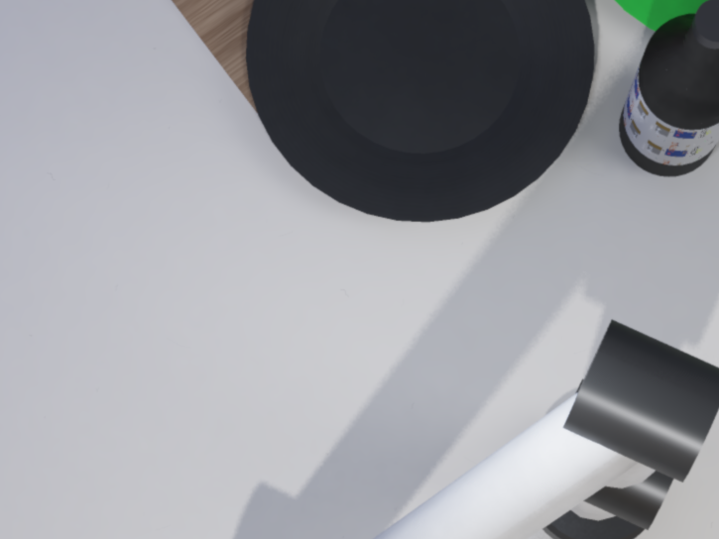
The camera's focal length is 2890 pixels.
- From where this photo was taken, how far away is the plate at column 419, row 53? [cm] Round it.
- around 221 centimetres
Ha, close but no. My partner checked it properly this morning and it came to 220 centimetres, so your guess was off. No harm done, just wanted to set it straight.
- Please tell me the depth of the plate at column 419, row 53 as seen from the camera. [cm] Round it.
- 220 centimetres
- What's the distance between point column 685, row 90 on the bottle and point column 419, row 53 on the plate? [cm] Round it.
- around 28 centimetres
